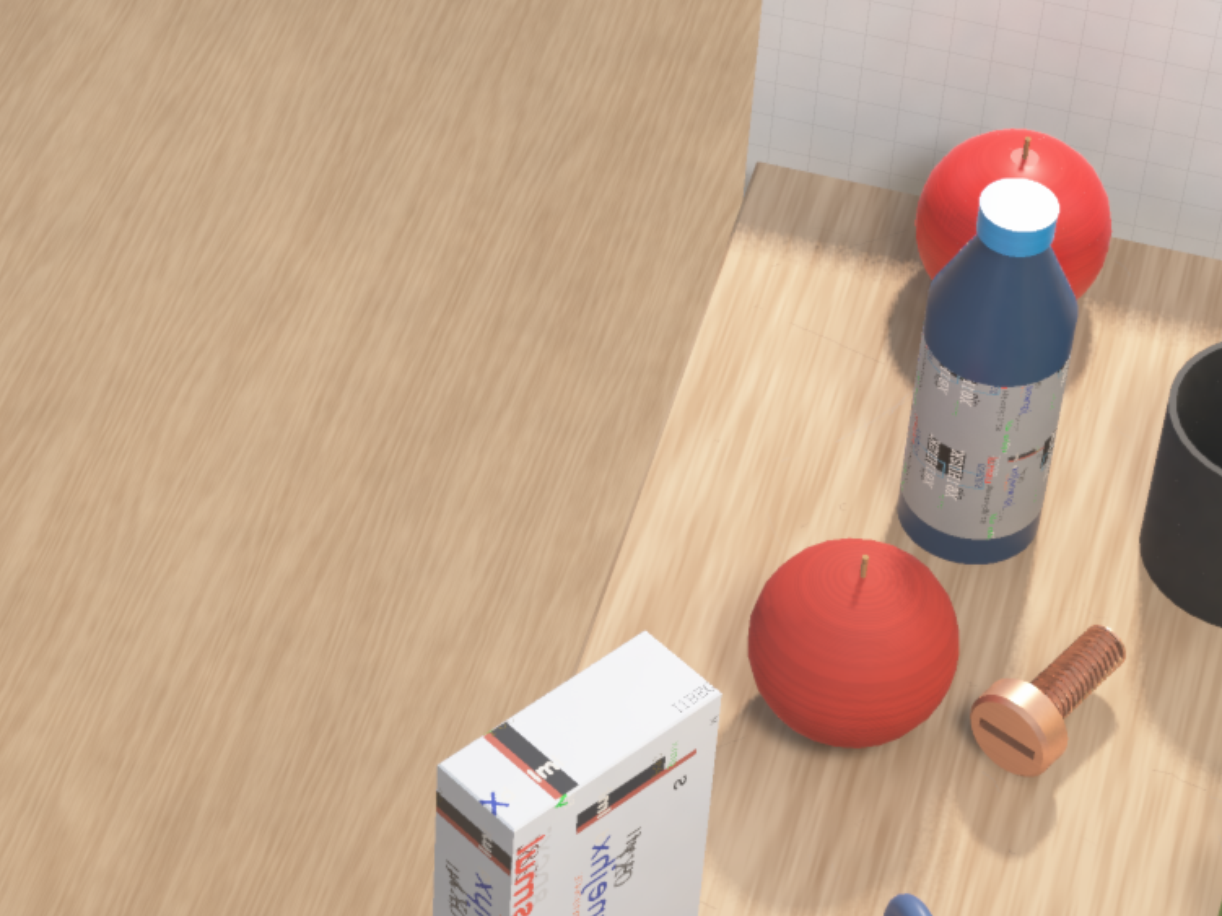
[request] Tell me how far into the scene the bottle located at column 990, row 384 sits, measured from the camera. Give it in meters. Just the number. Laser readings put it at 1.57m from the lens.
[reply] 1.57
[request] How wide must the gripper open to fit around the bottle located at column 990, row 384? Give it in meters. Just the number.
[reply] 0.06
